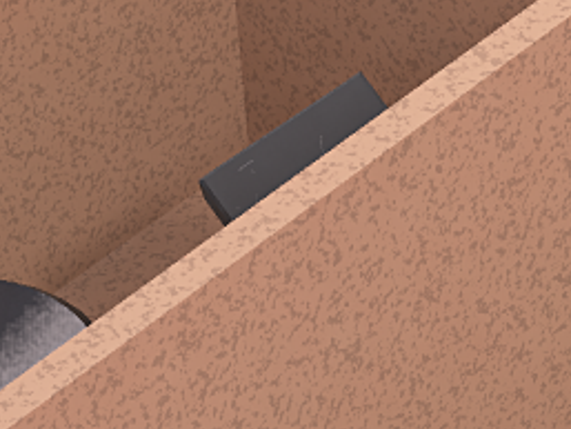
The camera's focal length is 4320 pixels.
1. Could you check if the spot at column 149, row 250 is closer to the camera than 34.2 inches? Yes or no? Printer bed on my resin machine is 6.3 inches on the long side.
no
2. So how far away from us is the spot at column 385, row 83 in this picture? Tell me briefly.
47.6 inches or so.
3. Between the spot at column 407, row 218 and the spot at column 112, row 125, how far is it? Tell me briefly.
Around 9.2 inches.
